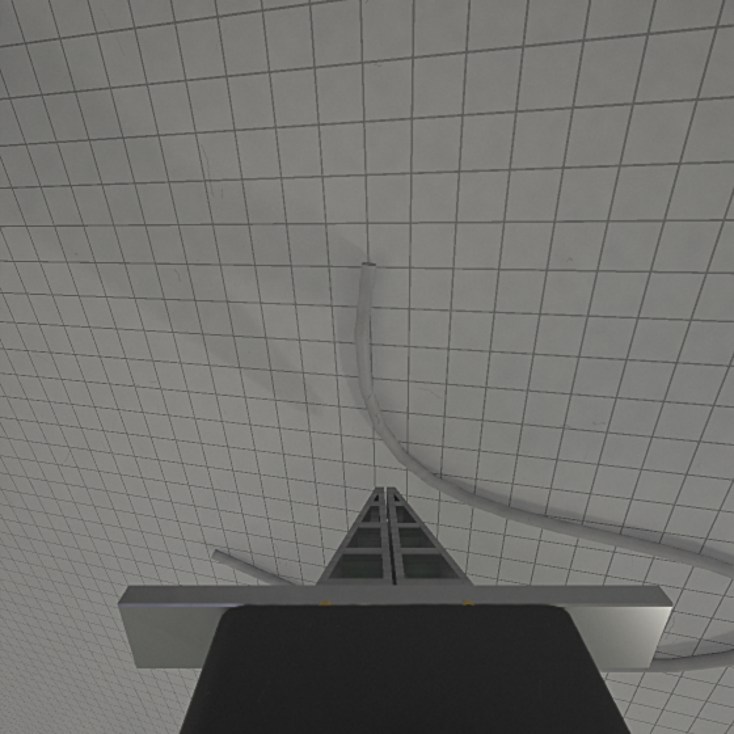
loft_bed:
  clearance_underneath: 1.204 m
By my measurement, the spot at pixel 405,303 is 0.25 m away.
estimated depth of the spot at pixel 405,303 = 0.25 m
